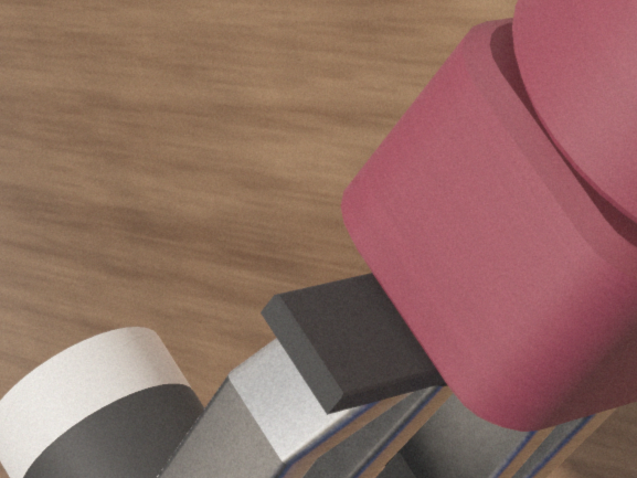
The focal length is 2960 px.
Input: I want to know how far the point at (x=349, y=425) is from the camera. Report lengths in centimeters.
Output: around 50.5 centimeters
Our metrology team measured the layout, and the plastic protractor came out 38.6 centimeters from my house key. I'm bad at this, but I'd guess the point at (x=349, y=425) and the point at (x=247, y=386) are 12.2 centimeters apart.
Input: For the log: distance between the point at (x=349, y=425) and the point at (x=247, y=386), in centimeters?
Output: around 1.9 centimeters
